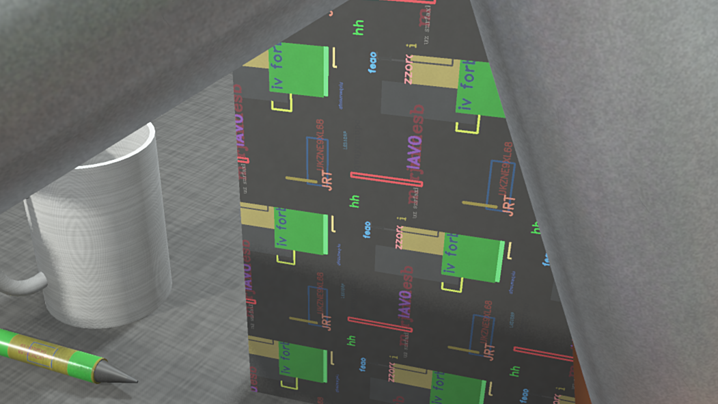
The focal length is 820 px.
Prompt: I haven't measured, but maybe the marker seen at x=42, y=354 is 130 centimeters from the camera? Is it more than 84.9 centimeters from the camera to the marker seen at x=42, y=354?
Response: nope

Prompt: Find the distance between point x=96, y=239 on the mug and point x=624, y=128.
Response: about 35.5 centimeters

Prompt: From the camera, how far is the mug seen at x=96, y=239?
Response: about 48.6 centimeters

